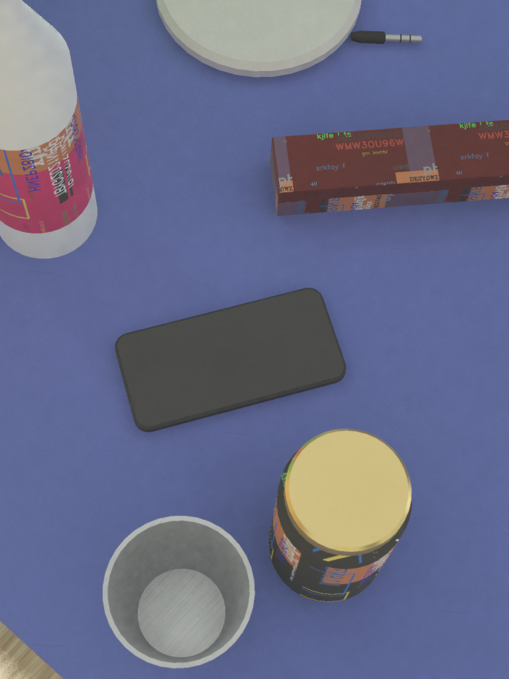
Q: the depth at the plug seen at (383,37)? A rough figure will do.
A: 96 centimetres
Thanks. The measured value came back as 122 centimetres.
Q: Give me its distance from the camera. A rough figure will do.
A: 122 centimetres
